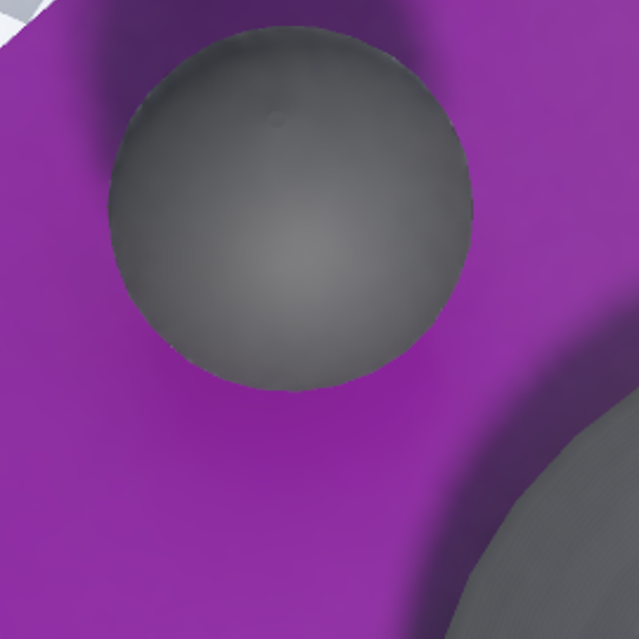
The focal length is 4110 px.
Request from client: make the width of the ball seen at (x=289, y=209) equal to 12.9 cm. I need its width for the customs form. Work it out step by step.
Depth: about 73.9 cm
Edge pixels: (107, 208), (472, 208)
Size in pixels = 472 - 107 = 365 px
Real size = depth * size in pixels / focal length = 73.9 * 365 / 4110 = 6.6 cm
